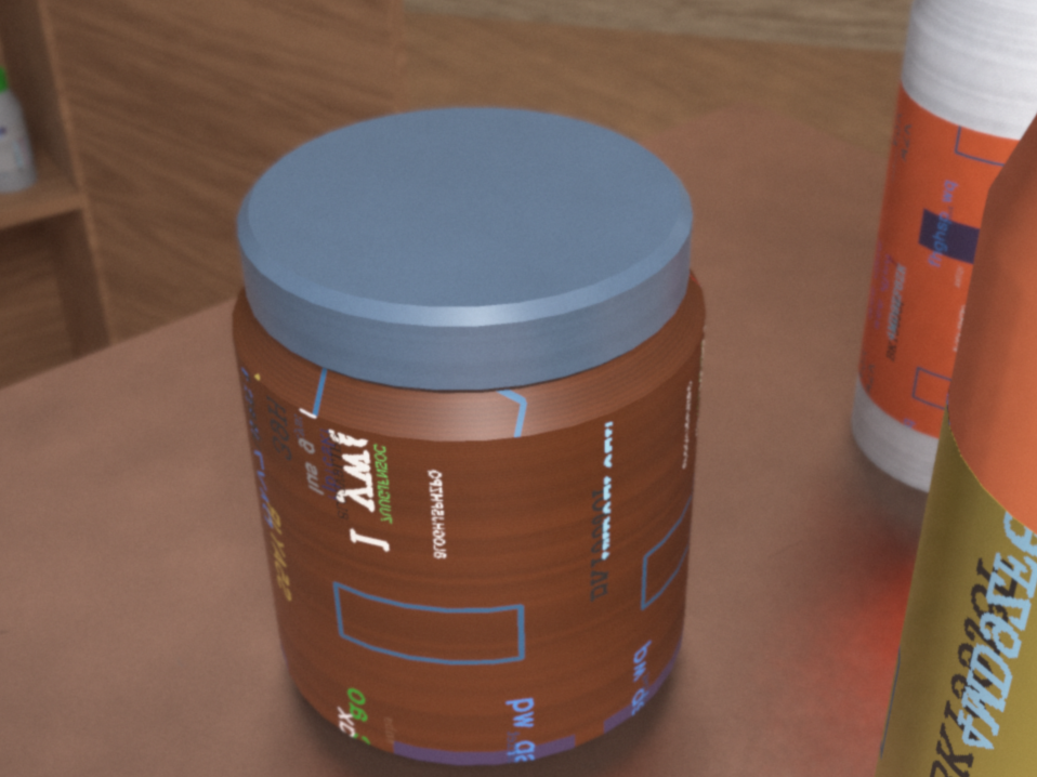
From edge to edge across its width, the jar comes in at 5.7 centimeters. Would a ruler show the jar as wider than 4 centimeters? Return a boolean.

True

